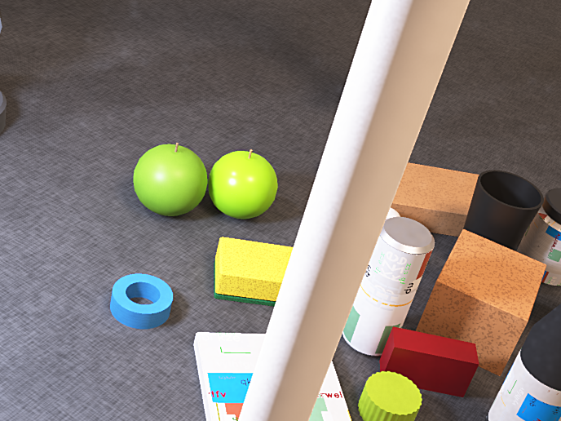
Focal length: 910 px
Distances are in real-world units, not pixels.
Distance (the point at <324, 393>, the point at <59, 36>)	70.9cm
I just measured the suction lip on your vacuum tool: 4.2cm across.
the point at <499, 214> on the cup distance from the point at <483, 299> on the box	12.3cm
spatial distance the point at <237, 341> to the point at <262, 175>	21.6cm
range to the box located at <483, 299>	86.2cm
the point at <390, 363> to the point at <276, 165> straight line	36.2cm
